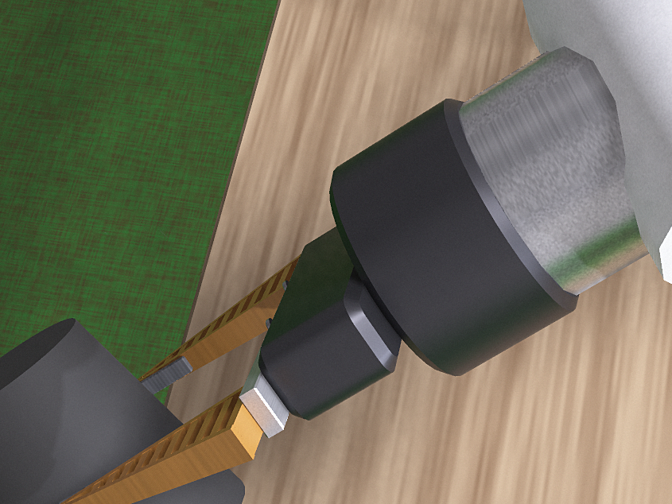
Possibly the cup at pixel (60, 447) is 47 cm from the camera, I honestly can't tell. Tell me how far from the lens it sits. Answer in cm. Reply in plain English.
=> The camera is separated from the cup at pixel (60, 447) by 52 cm.
